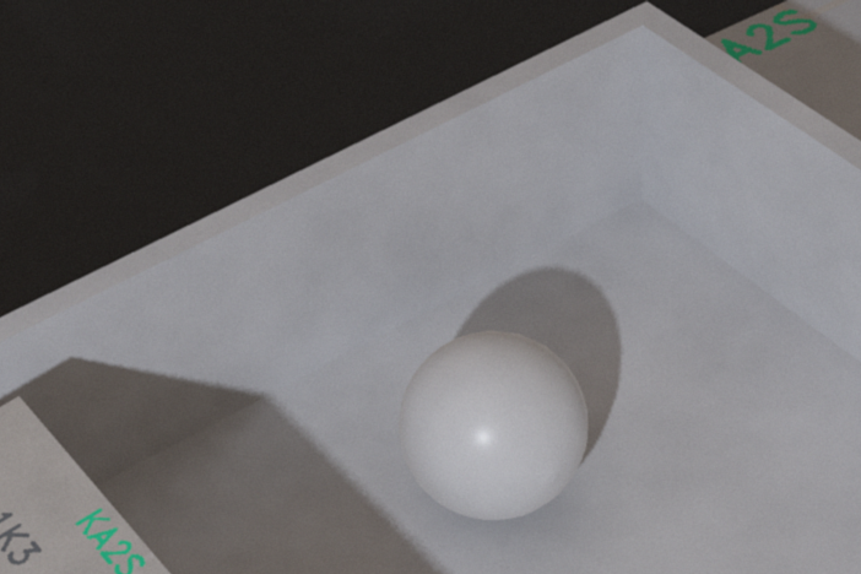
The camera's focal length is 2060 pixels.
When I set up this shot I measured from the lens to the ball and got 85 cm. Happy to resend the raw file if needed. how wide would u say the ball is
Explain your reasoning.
Distance from the camera = 85.0 cm (given)
Endpoints: (427, 492), (559, 359)
Apparent size = √((559 − 427)² + (492 − 359)²) = 187 px
Physical size = distance from the camera × apparent size / focal length = 85.0 × 187 / 2060 = 7.7 cm
